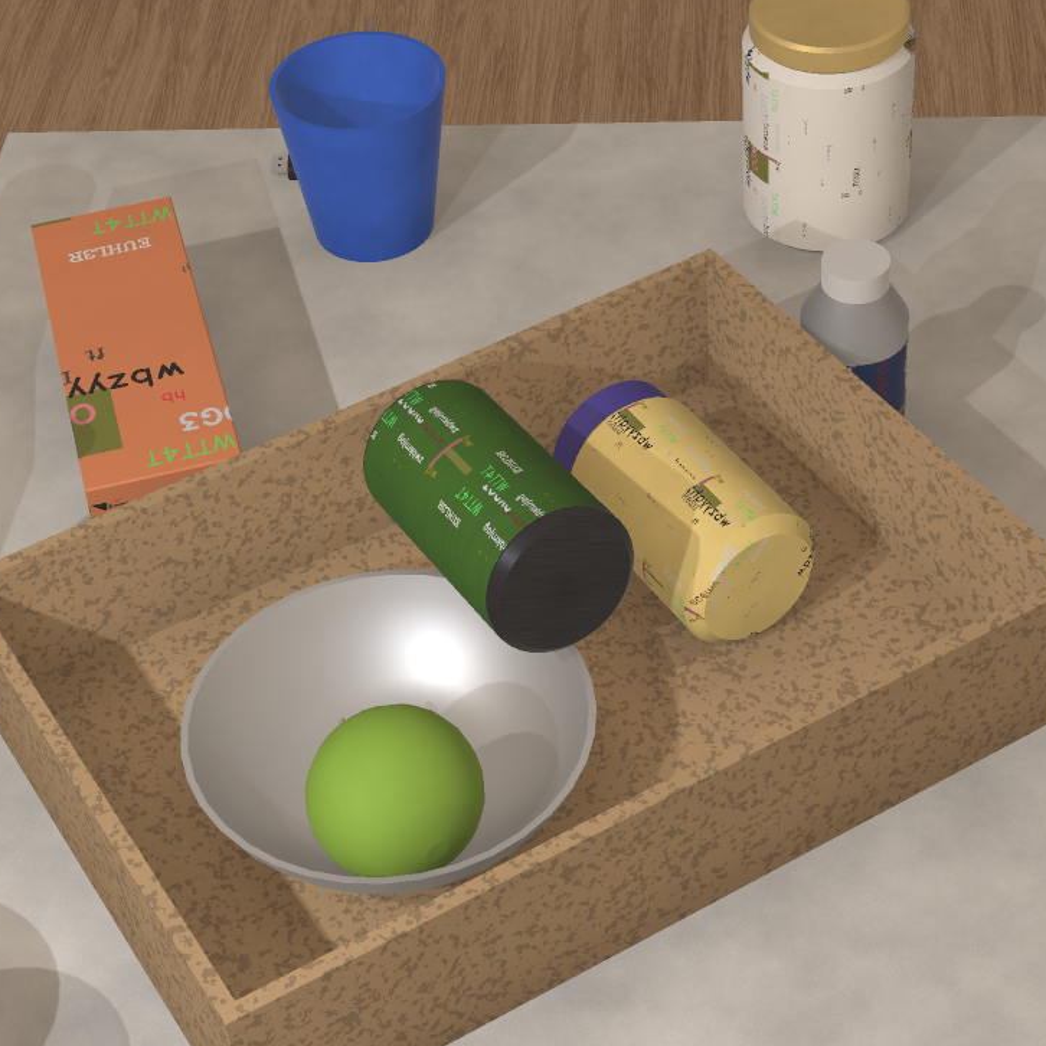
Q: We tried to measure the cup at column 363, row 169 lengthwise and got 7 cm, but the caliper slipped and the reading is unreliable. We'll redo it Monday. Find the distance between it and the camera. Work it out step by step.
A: Actual span ≈ 11.7 cm
Endpoints: (357, 32), (357, 261)
Span in pixels = 261 − 32 = 229 px
Focal length ≈ 2630 px
Depth = focal length × actual span ÷ span in pixels = 2630 × 11.7 ÷ 229 = 134.4 cm
